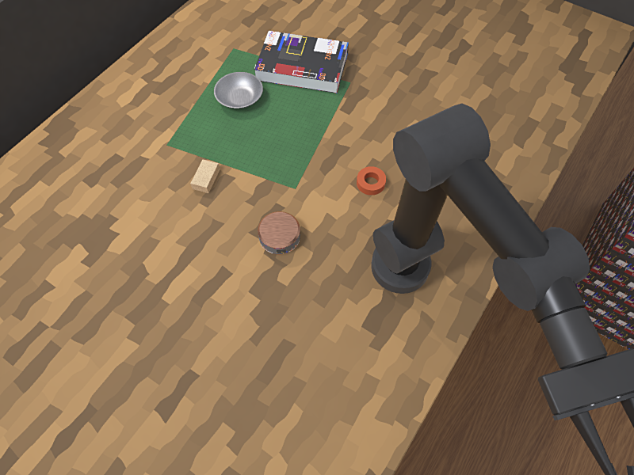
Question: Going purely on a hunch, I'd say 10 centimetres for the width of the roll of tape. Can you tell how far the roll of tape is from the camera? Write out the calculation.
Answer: Actual span ≈ 6.1 cm
Edges: (357, 180), (385, 180)
Apparent span = 385 - 357 = 28 px
Focal length ≈ 530 px
Depth = focal length × actual span / apparent span = 530 × 6.1 / 28 = 115.5 cm
